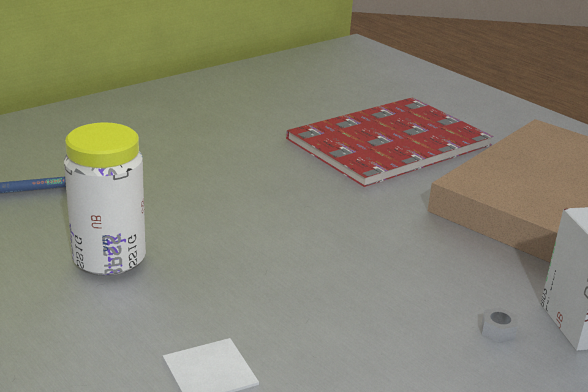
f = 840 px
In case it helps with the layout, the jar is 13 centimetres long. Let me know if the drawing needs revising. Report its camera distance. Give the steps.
True size ≈ 13.0 cm (given)
Edge pixels: (101, 122), (107, 274)
Size in pixels = √((107 − 101)² + (274 − 122)²) = 152 px
Distance = focal length × true size / size in pixels = 840 × 13.0 / 152 = 71.8 cm
